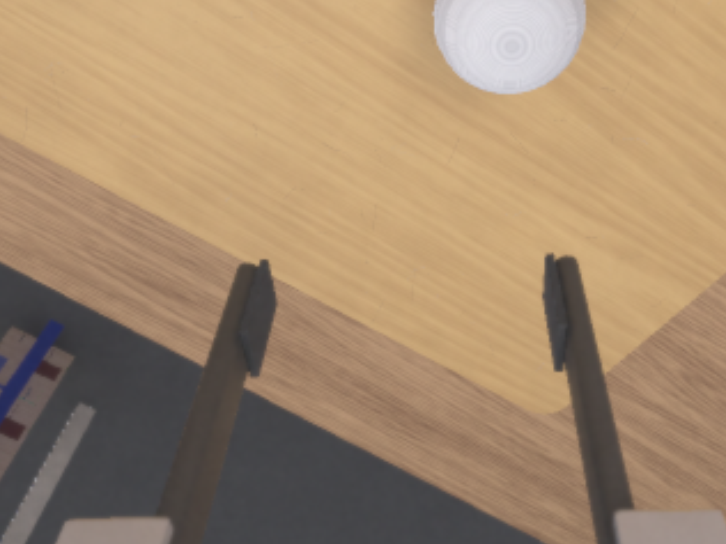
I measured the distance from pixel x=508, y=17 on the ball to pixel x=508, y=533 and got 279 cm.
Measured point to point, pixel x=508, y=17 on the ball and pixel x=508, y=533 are 279 cm apart.
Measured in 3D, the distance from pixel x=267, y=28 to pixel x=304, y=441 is 234 cm.
